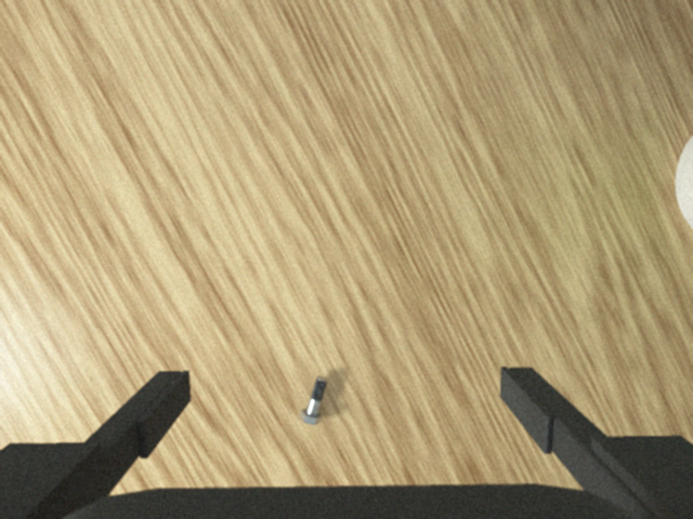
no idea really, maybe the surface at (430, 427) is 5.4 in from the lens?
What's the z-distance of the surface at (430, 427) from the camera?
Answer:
~12.7 in.
